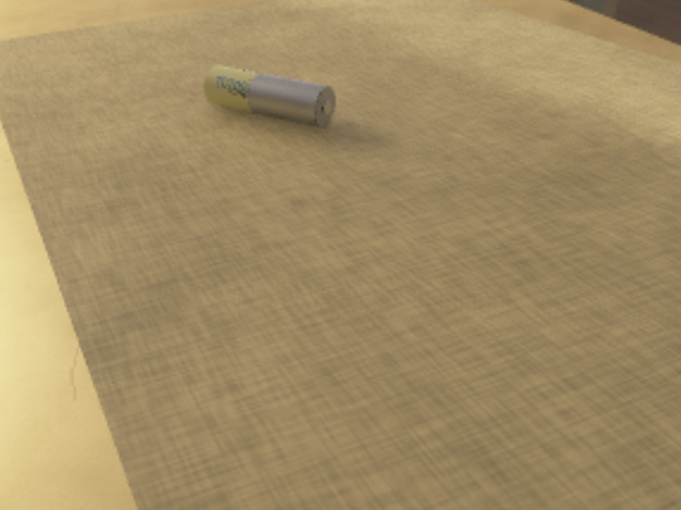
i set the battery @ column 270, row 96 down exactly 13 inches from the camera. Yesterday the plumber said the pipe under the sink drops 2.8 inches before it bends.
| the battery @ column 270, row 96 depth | 13 inches |
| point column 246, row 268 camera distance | 9 inches |
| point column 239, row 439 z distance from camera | 6.4 inches |
